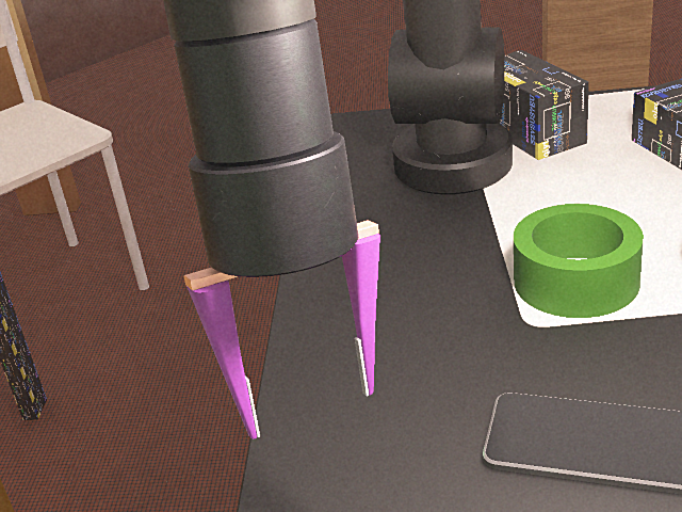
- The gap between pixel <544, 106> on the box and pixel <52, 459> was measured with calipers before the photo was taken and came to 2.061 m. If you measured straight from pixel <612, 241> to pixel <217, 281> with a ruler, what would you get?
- I get 0.618 m.
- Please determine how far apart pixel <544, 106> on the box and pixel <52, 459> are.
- From what you told me, 2.061 m.
